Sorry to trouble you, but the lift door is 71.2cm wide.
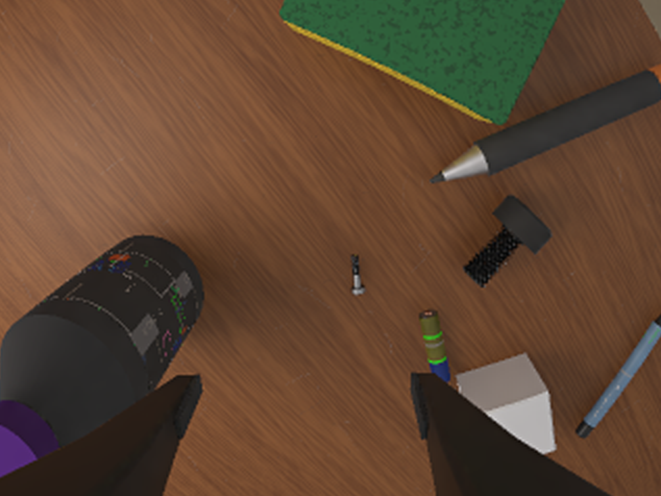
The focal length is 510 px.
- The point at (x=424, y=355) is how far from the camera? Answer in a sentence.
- Relative to the camera, the point at (x=424, y=355) sits at a depth of 28.2cm.
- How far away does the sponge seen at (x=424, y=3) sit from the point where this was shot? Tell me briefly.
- The scene depth at the sponge seen at (x=424, y=3) is 18.8cm.
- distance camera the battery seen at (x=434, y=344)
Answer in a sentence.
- In camera coordinates, the battery seen at (x=434, y=344) has a depth of 26.8cm.
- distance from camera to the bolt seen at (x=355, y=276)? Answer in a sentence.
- Measured from the camera, the bolt seen at (x=355, y=276) is 26.2cm away.
